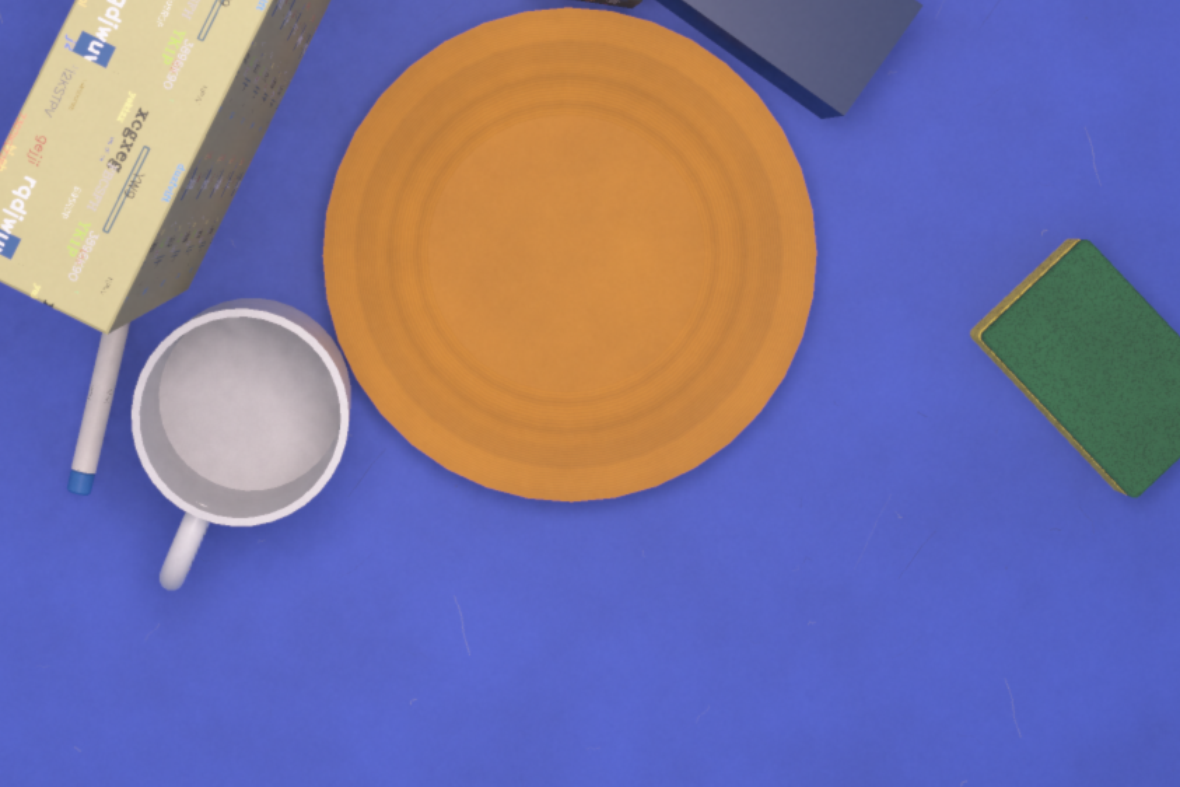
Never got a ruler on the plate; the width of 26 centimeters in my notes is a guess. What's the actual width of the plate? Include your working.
Distance from the camera ≈ 97.9 cm
Edges: (396, 81), (742, 427)
Span in pixels = sqrt((742 - 396)^2 + (427 - 81)^2) = 489 px
Focal length ≈ 2390 px
Physical span = distance from the camera * span in pixels / focal length = 97.9 * 489 / 2390 = 20.0 cm
